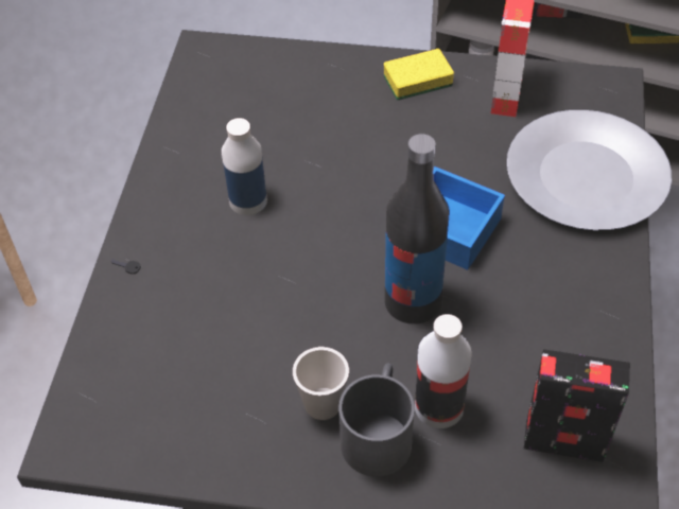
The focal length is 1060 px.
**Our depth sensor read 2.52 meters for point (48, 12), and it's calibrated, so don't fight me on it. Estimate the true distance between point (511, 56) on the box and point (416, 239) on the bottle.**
~0.37 meters

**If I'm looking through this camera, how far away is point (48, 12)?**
2.52 meters

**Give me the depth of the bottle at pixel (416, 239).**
~1.1 meters

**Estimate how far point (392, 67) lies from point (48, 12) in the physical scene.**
~1.35 meters

